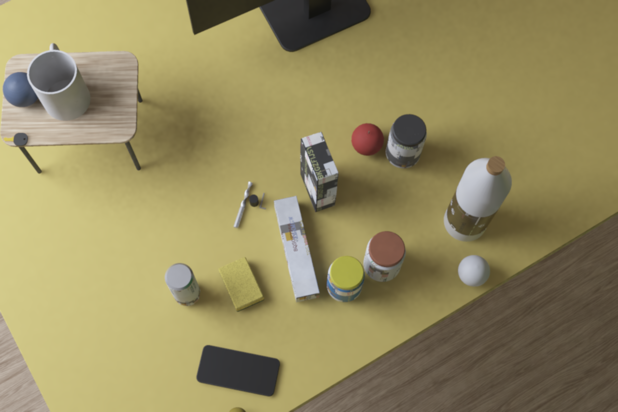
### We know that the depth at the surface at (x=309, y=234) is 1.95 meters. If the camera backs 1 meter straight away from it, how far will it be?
2.95 meters

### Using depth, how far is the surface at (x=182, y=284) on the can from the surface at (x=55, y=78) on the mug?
0.5 meters

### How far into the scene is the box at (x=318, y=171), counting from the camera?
1.79 meters

